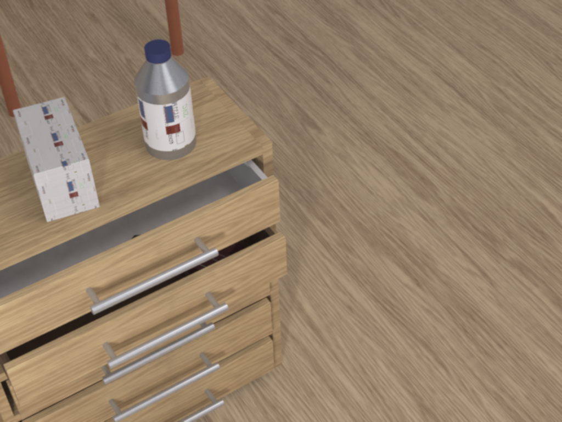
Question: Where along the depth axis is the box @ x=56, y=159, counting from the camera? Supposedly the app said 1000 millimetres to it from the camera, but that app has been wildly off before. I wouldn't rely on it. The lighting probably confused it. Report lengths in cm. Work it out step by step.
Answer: Actual span ≈ 6.4 cm
Edges: (29, 166), (85, 150)
Span in pixels = √((85 - 29)² + (166 - 150)²) = 58 px
Focal length ≈ 970 px
Distance = focal length × actual span / span in pixels = 970 × 6.4 / 58 = 107.0 cm
